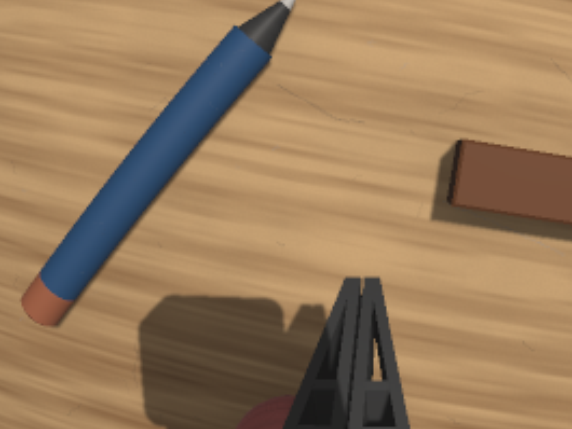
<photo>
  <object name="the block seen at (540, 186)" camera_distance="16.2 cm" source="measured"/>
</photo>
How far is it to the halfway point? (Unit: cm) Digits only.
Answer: 8.1
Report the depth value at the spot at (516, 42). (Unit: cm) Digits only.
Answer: 18.2
